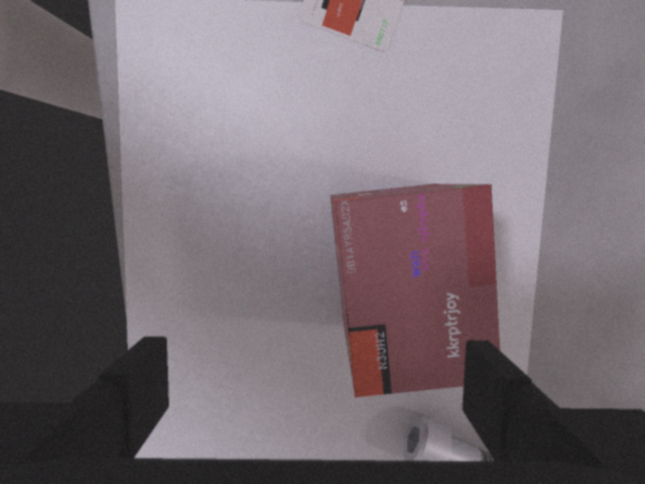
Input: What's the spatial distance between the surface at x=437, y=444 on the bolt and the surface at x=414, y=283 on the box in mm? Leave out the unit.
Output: 132
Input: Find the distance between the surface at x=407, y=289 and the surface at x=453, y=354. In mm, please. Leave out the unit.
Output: 34
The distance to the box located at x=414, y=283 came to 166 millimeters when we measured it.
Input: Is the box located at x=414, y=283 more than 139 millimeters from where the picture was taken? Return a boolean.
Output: true
